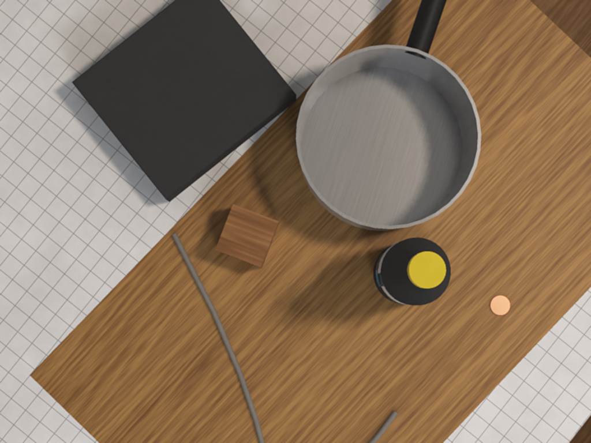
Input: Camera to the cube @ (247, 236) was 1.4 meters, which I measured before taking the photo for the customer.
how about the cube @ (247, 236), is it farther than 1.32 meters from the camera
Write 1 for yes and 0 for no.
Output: 1
